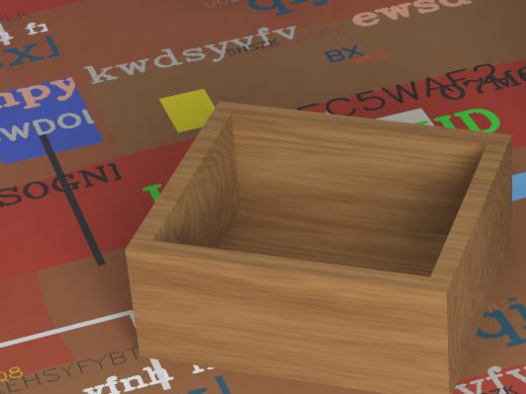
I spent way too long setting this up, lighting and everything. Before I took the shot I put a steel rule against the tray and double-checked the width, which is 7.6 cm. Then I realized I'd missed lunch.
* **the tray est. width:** 7.6 cm.
